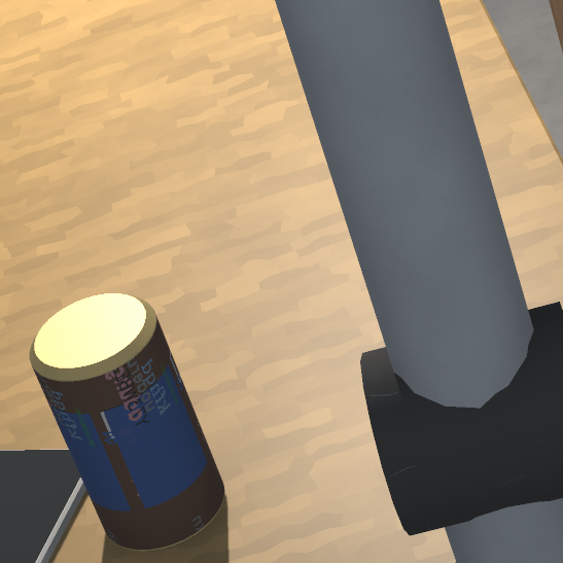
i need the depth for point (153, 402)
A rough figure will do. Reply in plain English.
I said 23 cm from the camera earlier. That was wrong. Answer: Depth: 118 cm.
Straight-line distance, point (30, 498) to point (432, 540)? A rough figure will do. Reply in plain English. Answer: About 23 cm.
